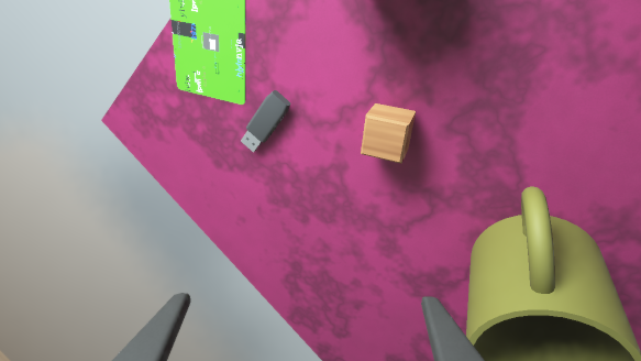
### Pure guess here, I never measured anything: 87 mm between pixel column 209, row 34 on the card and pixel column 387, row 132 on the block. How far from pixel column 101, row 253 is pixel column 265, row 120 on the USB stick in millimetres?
272 mm

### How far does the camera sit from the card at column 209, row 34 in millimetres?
245 mm

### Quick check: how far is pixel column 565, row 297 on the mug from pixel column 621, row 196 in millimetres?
77 mm

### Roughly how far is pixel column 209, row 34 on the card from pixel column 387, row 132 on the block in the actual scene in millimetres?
131 mm

